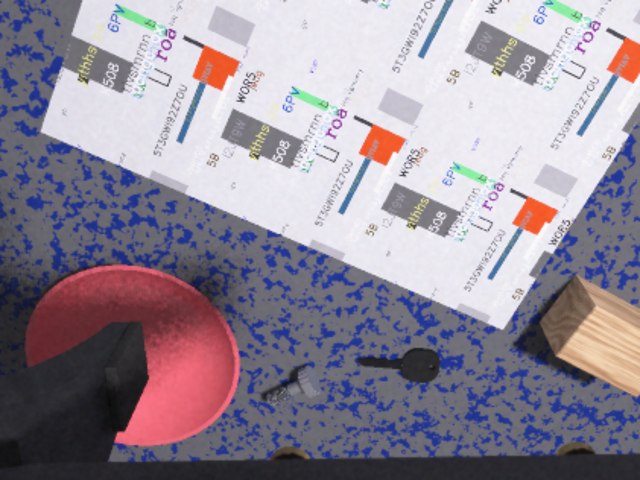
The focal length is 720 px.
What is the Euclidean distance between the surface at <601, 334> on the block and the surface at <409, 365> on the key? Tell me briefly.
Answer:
Roughly 11.9 cm in a straight line.
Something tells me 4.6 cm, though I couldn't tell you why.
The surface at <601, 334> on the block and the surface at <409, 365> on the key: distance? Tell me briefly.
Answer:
Just about 11.9 cm.
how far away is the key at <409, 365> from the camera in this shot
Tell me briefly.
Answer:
Estimated at 46 cm.
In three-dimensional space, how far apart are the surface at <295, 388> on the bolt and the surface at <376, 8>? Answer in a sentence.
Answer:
It comes to 23.4 cm.
